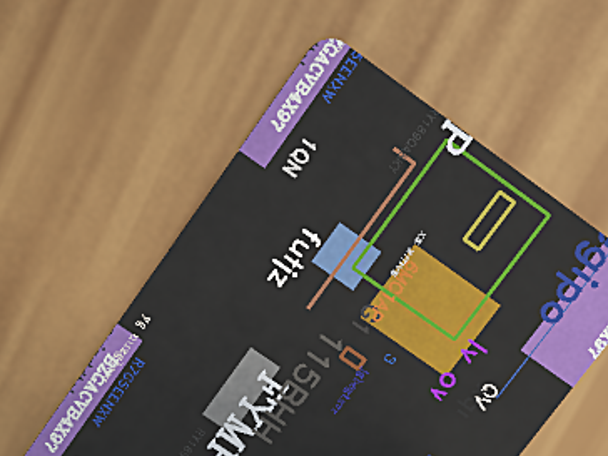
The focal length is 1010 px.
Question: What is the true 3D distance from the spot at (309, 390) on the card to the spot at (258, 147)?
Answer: 32 mm

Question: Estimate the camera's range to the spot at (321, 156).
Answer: 128 mm

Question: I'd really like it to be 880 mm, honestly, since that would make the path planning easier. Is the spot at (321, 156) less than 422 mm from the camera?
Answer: yes

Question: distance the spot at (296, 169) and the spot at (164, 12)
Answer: 25 mm

